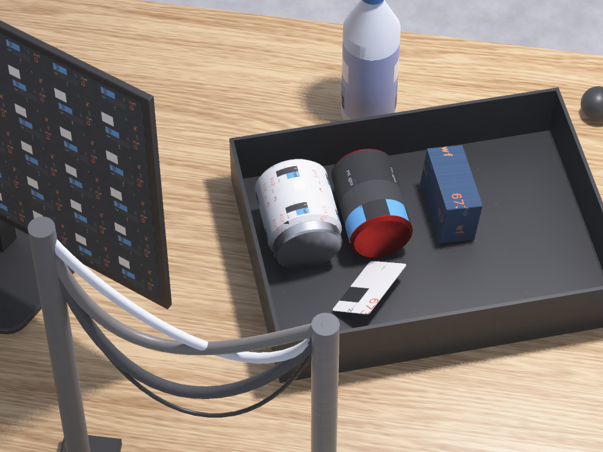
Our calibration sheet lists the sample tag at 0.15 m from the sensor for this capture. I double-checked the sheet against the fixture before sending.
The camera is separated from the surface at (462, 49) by 2.53 m.
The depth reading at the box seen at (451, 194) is 2.3 m.
